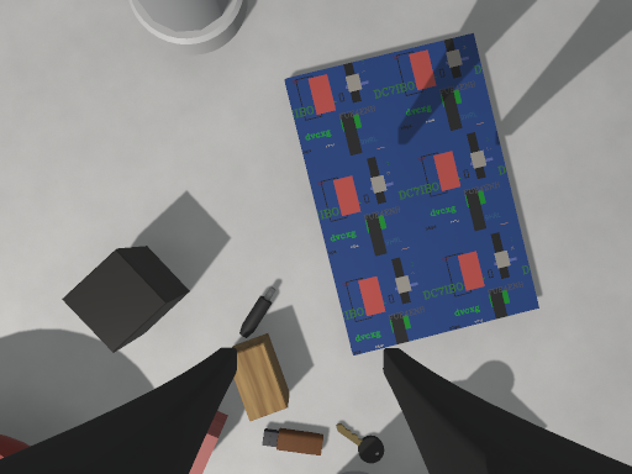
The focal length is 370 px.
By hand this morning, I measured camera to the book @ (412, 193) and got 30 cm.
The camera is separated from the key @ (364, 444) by 31 cm.
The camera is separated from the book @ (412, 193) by 30 cm.
